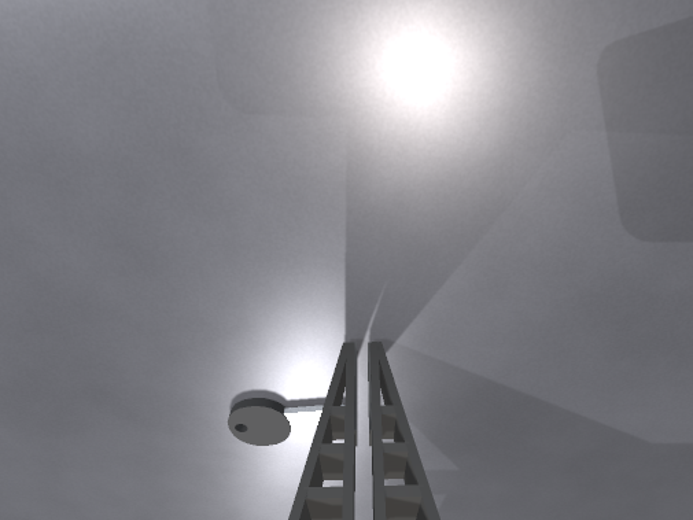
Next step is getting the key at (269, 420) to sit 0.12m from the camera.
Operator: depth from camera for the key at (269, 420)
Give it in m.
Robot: About 0.14m
